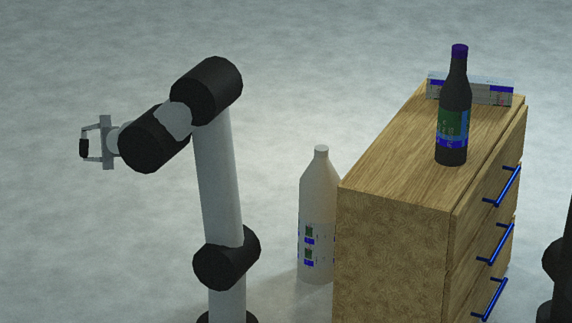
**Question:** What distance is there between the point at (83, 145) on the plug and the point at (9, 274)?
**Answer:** 0.42 m

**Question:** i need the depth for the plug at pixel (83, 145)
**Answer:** 2.65 m

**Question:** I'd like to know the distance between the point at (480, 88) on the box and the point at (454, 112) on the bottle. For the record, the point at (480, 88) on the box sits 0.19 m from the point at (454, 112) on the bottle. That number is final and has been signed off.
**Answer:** 0.19 m

